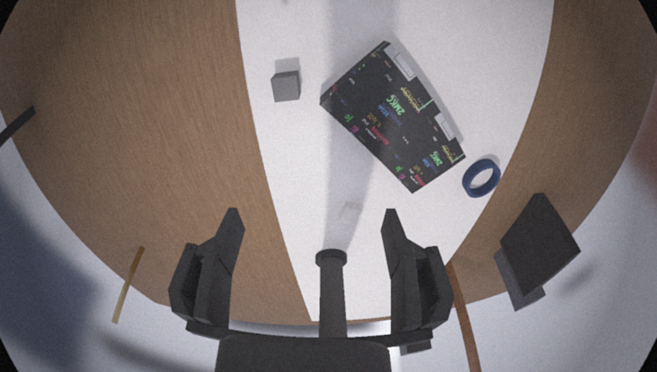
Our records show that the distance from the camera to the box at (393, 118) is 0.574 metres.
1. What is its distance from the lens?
That's 0.574 metres.
